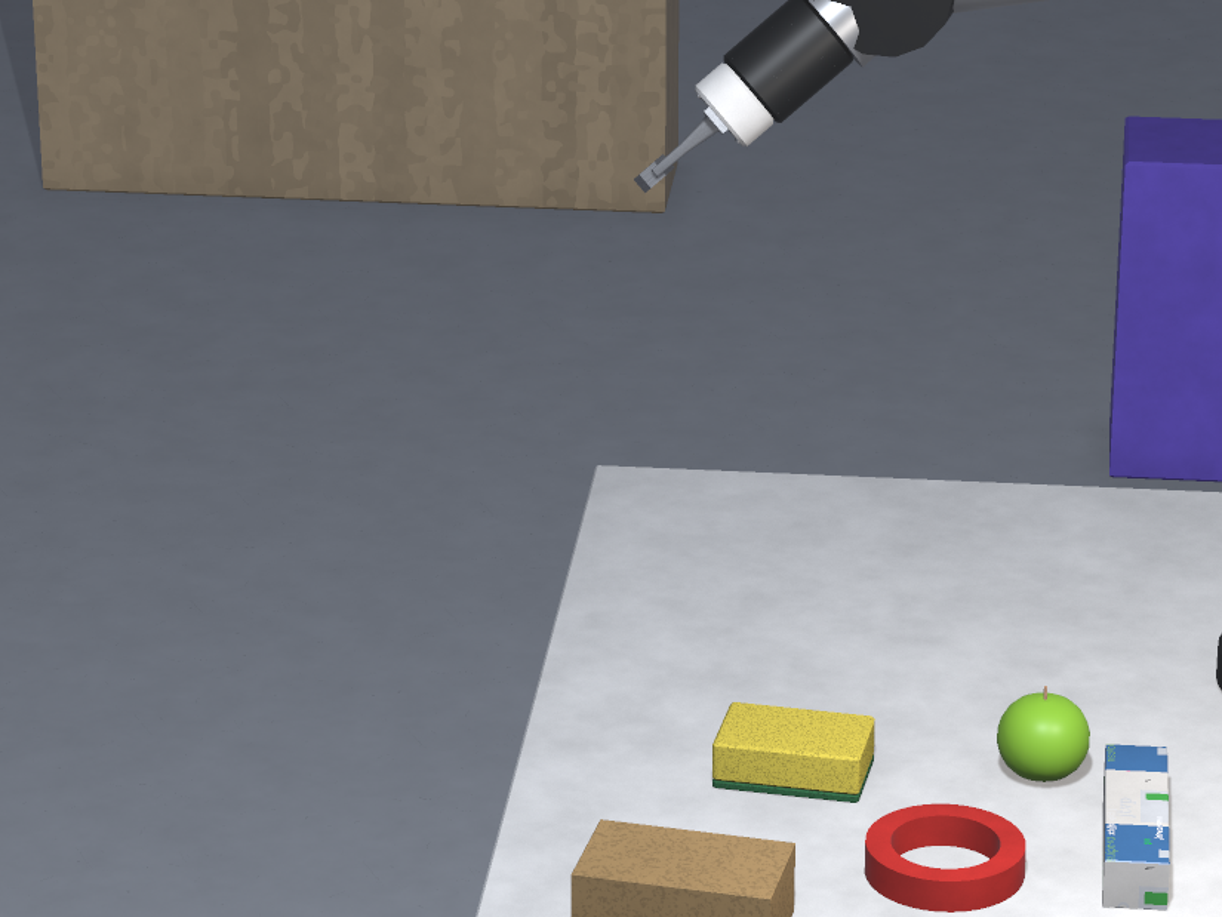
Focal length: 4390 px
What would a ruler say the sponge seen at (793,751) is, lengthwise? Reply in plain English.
The overall length of the sponge seen at (793,751) works out to 0.4 ft.
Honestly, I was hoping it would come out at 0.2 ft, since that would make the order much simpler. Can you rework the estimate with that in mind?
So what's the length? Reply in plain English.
The true length of the sponge seen at (793,751), not its pixel size, is 0.4 ft.
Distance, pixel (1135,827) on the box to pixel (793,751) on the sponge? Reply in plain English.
From pixel (1135,827) on the box to pixel (793,751) on the sponge it is 0.8 ft.
